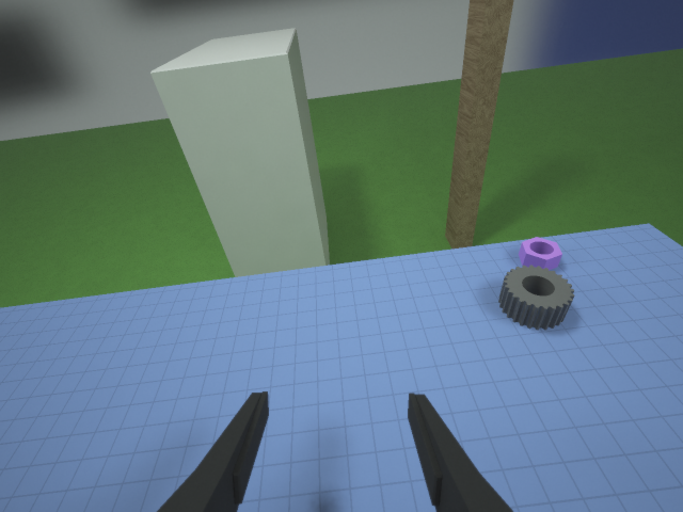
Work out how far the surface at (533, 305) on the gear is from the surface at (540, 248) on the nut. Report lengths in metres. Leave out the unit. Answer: 0.062
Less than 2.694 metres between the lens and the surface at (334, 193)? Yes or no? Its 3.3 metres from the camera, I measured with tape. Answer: no
